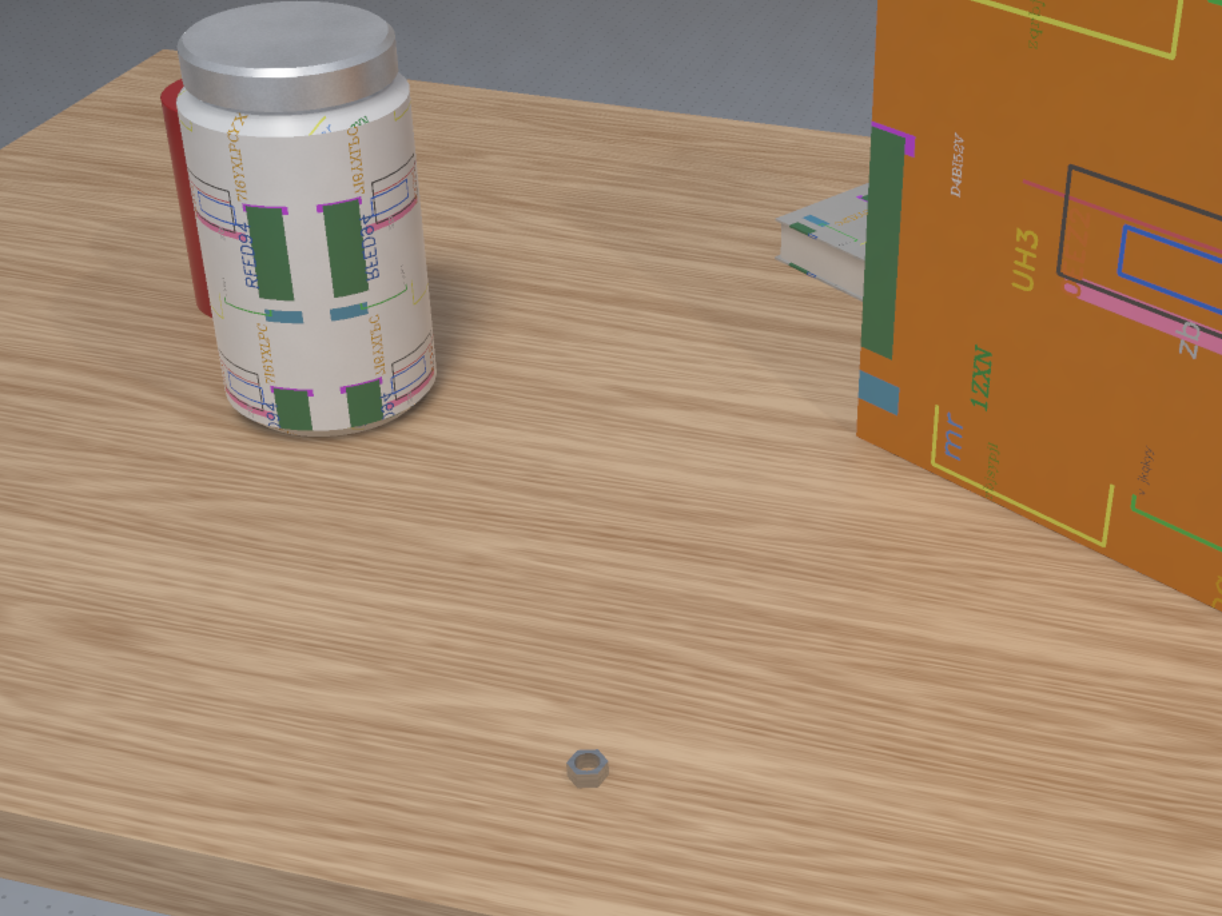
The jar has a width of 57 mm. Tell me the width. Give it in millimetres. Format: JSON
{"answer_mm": 57}
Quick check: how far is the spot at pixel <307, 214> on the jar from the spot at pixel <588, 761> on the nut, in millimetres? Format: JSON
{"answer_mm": 167}
